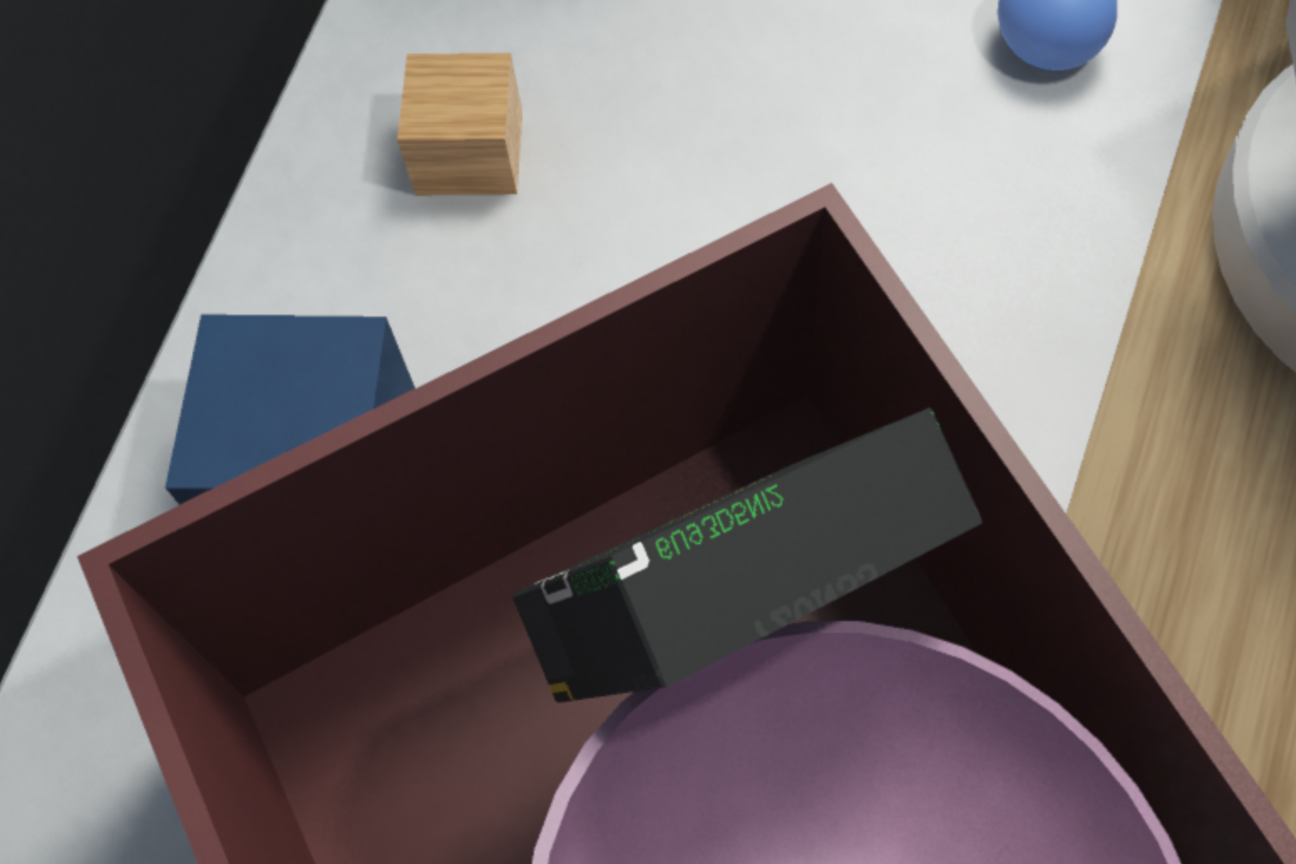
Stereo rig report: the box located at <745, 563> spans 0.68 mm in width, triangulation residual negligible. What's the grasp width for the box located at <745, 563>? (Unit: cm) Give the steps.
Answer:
0.68 mm can't be right, so I'll go by the picture.
Distance from the camera ≈ 33.0 cm
Edges: (717, 499), (777, 628)
Size in pixels = √((777 − 717)² + (628 − 499)²) = 142 px
Focal length ≈ 1630 px
Real size = distance from the camera × size in pixels ÷ focal length = 33.0 × 142 ÷ 1630 = 2.9 cm
